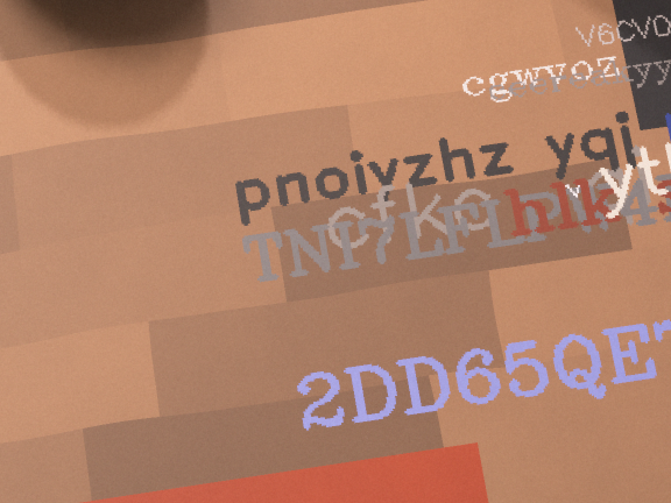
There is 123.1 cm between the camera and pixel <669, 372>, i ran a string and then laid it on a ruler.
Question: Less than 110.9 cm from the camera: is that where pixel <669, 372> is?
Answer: No.

